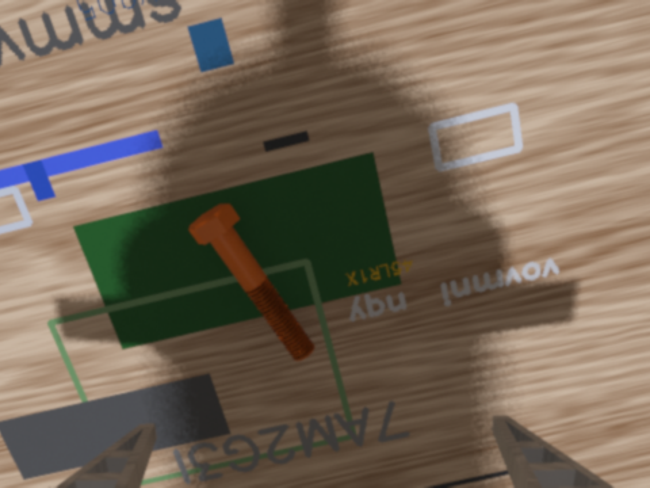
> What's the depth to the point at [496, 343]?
It's 18.9 centimetres away.
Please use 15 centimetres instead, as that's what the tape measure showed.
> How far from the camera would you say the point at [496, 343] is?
15 centimetres, as you mentioned.
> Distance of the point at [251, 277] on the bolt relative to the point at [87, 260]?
Straight line: 4.1 centimetres.
